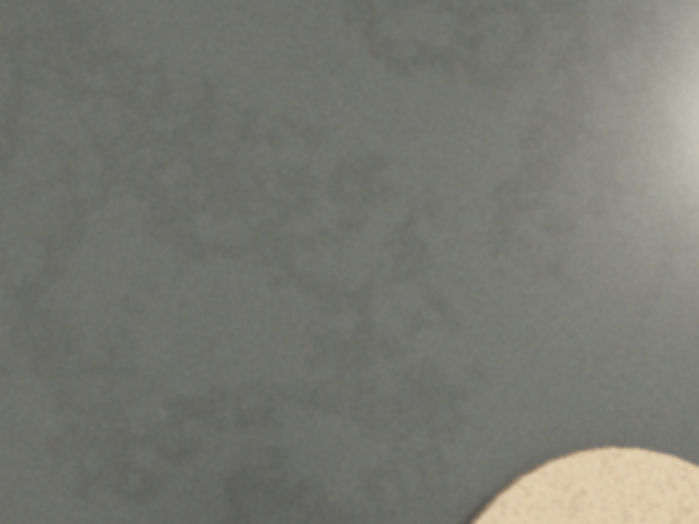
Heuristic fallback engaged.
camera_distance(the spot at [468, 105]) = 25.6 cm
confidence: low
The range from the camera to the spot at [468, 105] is 25.9 cm.
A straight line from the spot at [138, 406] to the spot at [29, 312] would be 3.8 cm long.
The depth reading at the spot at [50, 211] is 24.2 cm.
